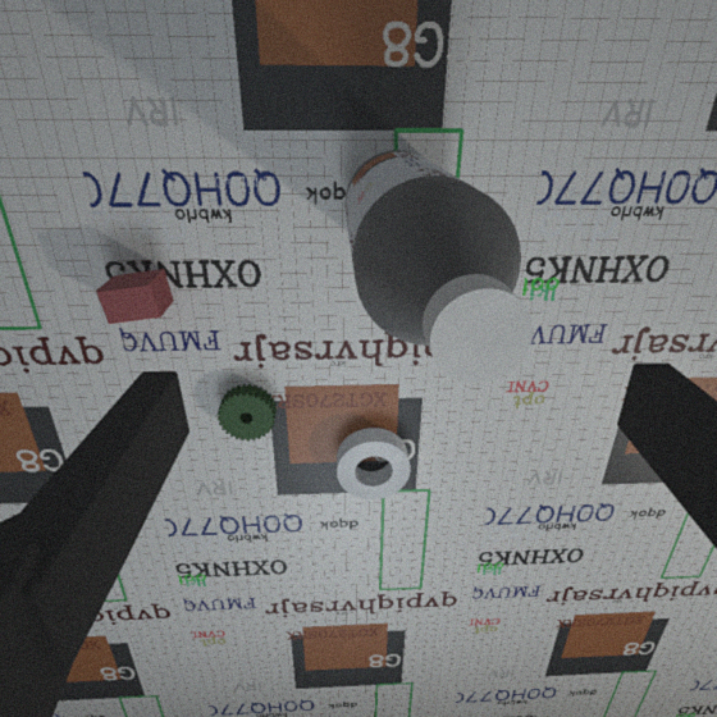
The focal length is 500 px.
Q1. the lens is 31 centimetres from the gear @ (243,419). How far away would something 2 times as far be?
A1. 62 centimetres

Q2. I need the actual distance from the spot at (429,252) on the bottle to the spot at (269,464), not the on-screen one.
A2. 24.3 centimetres

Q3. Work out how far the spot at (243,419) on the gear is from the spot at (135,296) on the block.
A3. 10 centimetres

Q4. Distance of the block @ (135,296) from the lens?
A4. 25.2 centimetres

